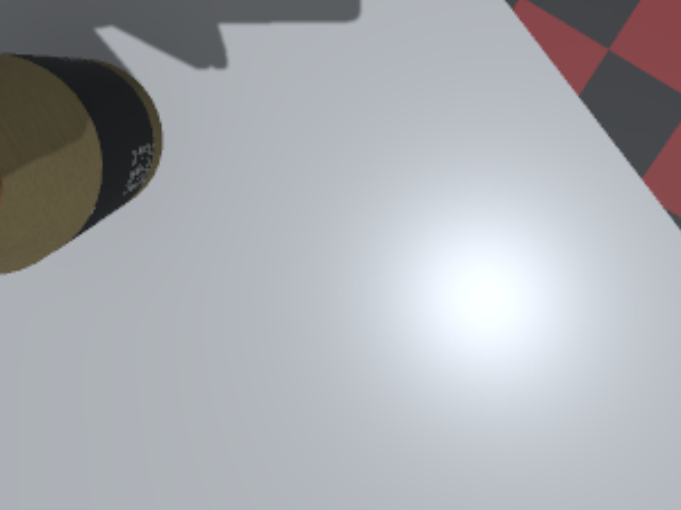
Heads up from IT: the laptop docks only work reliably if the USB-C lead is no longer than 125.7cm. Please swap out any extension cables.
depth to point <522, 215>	26.1cm
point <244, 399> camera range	27.3cm
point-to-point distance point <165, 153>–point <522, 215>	11.5cm
